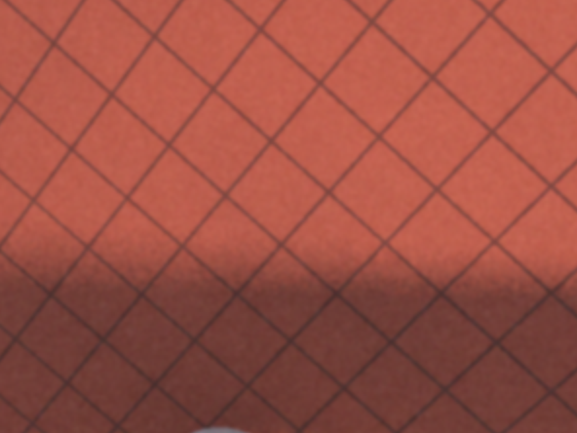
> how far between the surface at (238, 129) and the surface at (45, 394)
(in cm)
That's roughly 13.8cm.
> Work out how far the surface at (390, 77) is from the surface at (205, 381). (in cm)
It's about 13.5cm.
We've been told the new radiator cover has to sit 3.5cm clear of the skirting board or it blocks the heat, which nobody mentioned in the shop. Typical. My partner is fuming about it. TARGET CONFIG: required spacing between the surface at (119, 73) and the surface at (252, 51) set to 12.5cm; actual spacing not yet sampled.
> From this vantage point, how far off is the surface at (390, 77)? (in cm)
29.9cm.
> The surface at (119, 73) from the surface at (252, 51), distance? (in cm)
Close to 4.8cm.
